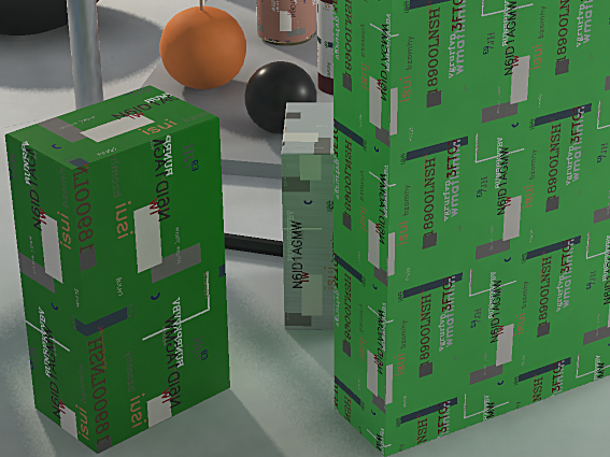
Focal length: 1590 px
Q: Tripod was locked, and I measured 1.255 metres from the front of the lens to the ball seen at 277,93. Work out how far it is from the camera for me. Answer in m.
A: 1.255 metres
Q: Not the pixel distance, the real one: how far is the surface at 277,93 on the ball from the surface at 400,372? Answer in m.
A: around 0.406 metres
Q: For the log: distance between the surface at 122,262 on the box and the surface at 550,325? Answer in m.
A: around 0.259 metres
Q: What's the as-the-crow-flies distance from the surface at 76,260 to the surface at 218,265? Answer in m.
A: around 0.104 metres
